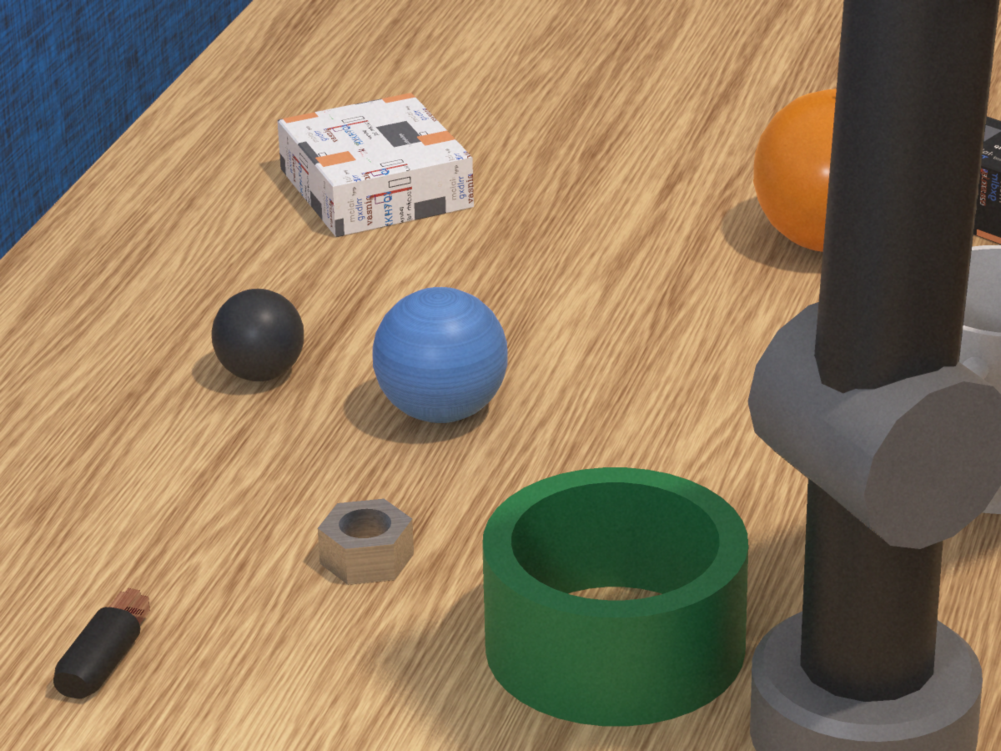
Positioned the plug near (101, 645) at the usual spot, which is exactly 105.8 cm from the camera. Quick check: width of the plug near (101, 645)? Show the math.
Distance ~ 105.8 cm (your figure)
Opposite edges: (83, 629), (121, 658)
Size in pixels = sqrt((121 - 83)**2 + (658 - 629)**2) = 48 px
Focal length ~ 2870 px
Actual size = distance * size in pixels / focal length = 105.8 * 48 / 2870 = 1.8 cm
